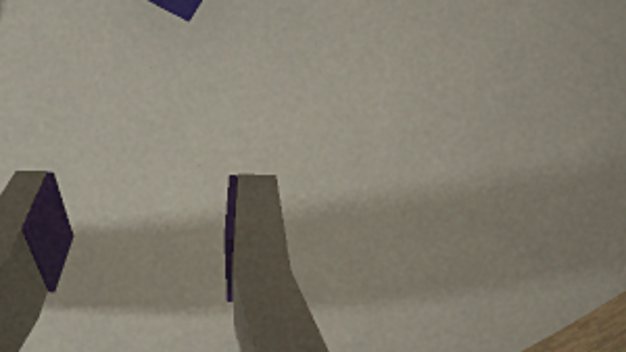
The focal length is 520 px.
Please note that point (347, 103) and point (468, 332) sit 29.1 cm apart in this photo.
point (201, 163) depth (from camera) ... 29.8 cm
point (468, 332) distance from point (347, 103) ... 29.1 cm
